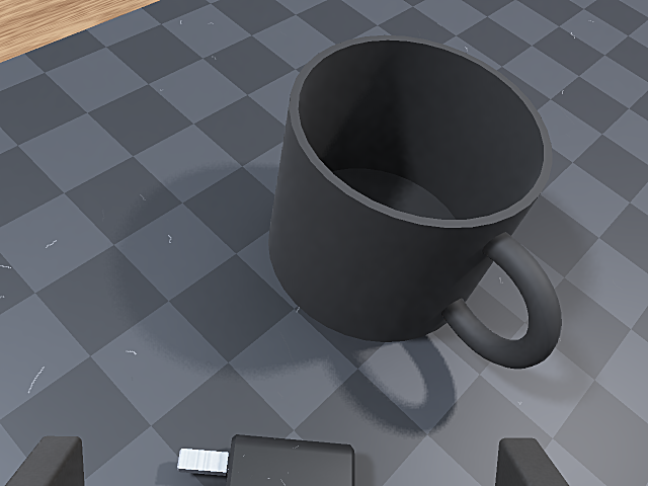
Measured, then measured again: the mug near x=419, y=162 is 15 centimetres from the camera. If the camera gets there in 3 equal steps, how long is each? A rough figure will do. 5 centimetres
